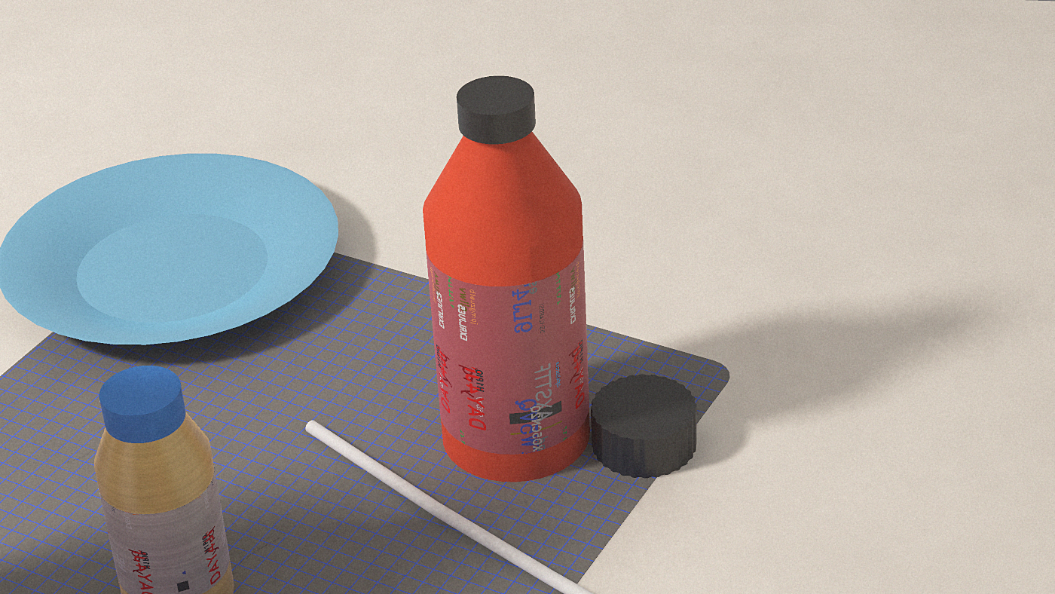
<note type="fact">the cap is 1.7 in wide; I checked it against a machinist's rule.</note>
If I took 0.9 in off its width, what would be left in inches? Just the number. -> 0.8
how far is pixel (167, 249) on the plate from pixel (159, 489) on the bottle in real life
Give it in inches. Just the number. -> 10.6
